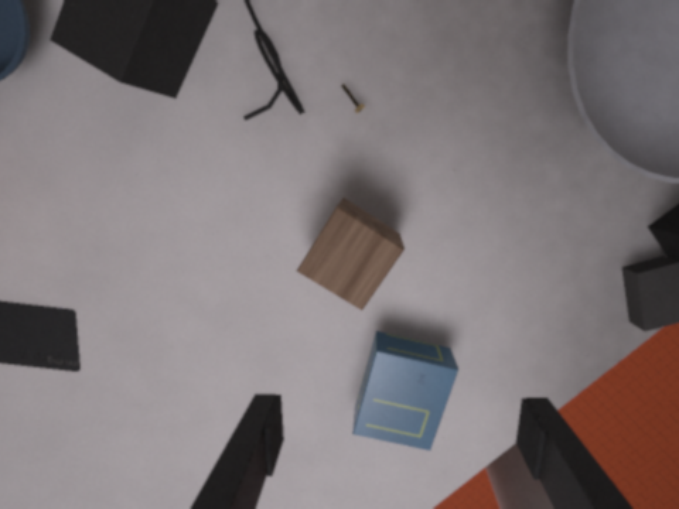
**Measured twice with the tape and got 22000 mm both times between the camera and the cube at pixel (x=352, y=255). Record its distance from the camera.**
That 22000 mm doesn't fit this picture. I'd estimate 224 mm.

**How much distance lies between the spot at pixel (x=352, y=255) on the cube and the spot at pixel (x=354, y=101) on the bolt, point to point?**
~102 mm

